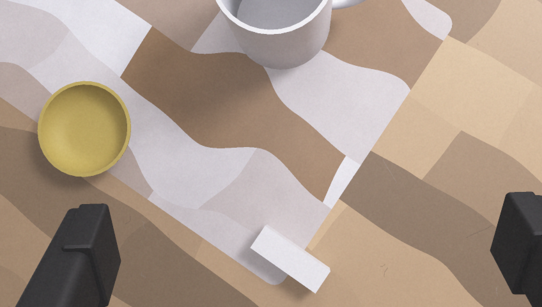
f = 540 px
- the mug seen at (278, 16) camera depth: 46.1 centimeters.
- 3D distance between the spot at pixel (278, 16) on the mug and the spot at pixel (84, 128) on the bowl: 19.5 centimeters.
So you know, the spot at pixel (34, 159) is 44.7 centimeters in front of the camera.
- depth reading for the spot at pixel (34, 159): 44.7 centimeters.
